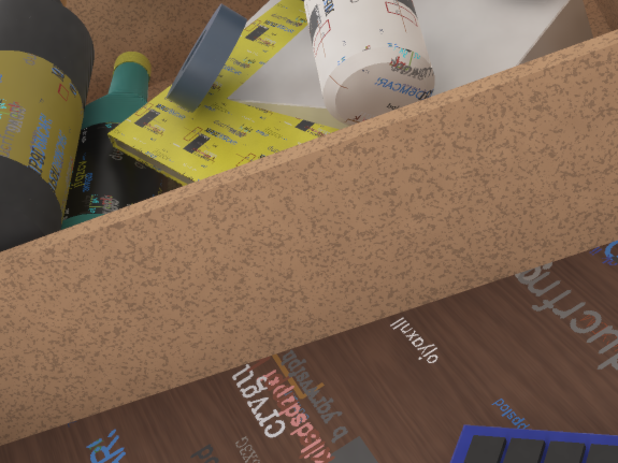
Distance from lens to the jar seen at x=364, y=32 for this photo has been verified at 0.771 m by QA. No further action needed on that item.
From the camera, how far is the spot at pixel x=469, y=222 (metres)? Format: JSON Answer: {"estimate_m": 0.762}
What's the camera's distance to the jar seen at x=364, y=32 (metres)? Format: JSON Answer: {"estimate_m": 0.771}
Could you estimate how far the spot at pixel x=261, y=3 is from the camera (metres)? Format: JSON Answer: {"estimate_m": 1.18}
